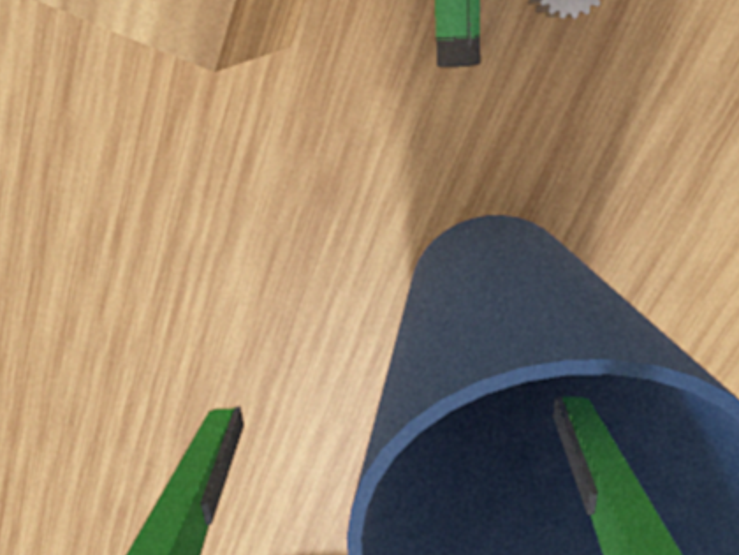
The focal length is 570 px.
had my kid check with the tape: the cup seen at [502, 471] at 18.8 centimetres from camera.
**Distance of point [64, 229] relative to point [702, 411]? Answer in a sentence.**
I get 21.9 centimetres.

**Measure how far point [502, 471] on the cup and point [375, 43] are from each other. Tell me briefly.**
14.6 centimetres

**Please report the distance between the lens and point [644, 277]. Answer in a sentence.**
The depth is 21.5 centimetres.

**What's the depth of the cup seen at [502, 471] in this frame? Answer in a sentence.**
I'll go with the given 18.8 centimetres.

